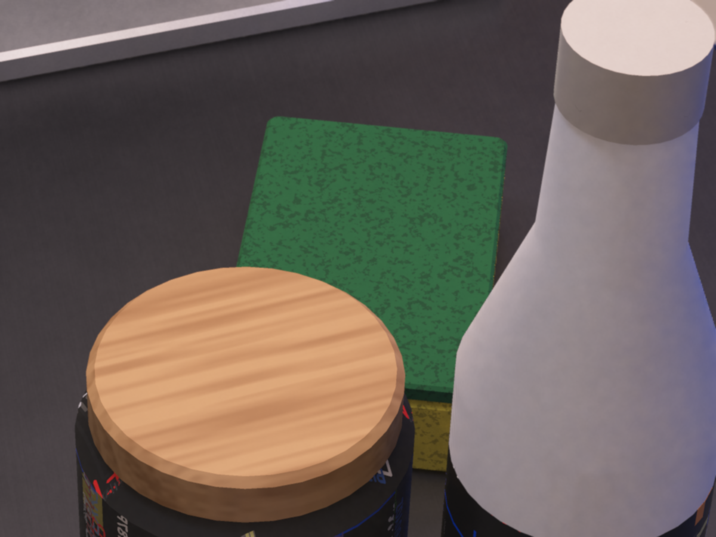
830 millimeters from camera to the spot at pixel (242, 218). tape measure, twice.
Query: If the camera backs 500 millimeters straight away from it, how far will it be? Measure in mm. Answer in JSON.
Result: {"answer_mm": 1330}
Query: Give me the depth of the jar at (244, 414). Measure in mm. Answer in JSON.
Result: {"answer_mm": 617}
